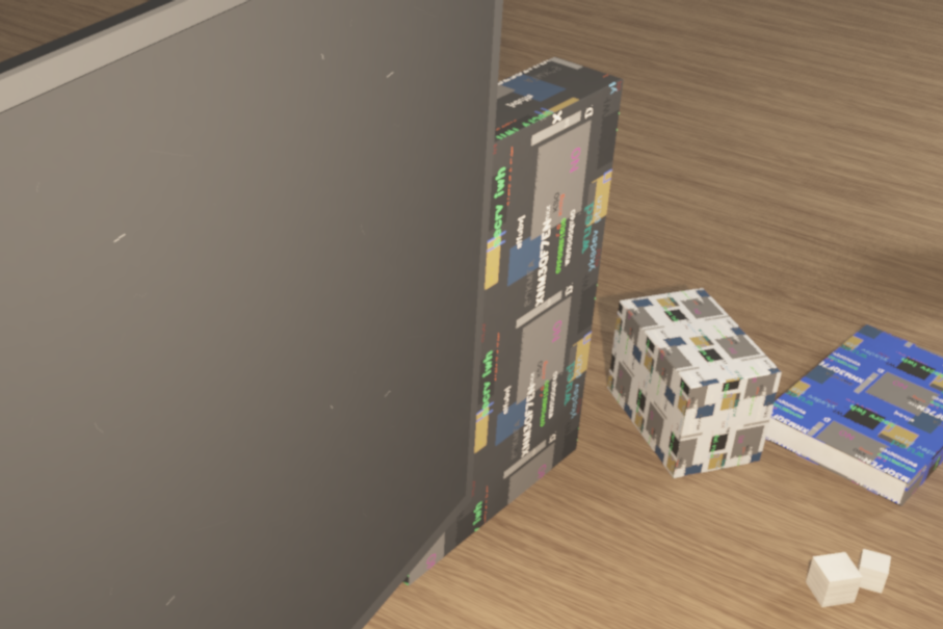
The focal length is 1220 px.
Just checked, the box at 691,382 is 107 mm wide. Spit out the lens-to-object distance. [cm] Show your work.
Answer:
Real span: about 10.7 cm (your figure)
Edge pixels: (633, 422), (748, 337)
Span in pixels = sqrt((748 - 633)^2 + (422 - 337)^2) = 143 px
Distance = focal length * real span / span in pixels = 1220 * 10.7 / 143 = 91.3 cm
